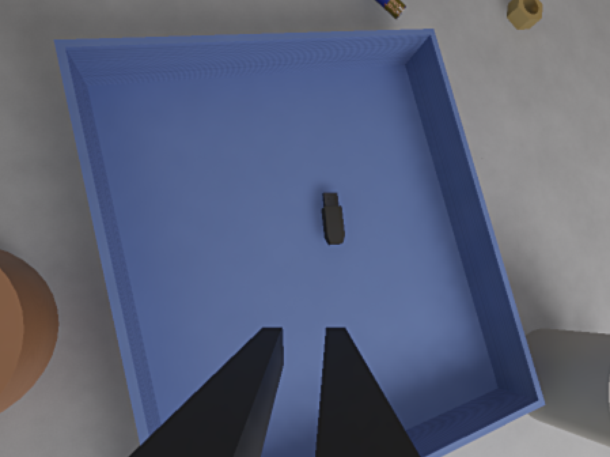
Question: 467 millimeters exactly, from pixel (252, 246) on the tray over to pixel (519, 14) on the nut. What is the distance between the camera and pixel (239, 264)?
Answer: 344 millimeters.

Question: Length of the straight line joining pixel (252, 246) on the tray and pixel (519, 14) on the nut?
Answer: 467 millimeters.

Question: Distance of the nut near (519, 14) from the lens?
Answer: 479 millimeters.

